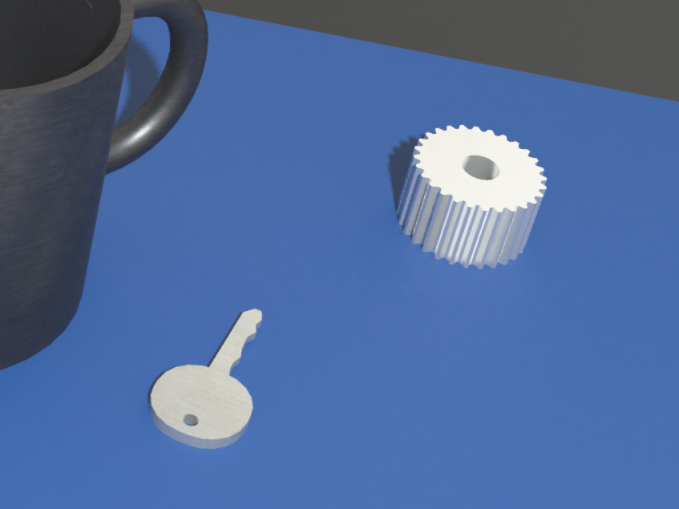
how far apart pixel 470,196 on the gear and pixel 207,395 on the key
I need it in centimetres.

10.1

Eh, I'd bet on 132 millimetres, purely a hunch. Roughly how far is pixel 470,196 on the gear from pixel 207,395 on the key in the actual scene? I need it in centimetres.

10.1

